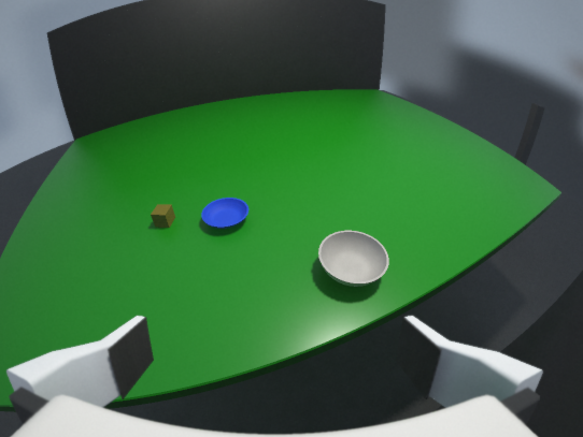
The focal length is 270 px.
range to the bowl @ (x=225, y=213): 45.5cm
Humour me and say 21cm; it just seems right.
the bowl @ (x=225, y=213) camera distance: 45.5cm
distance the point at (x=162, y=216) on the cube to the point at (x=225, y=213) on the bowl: 11cm
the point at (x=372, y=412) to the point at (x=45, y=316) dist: 110.6cm
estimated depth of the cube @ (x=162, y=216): 41.1cm
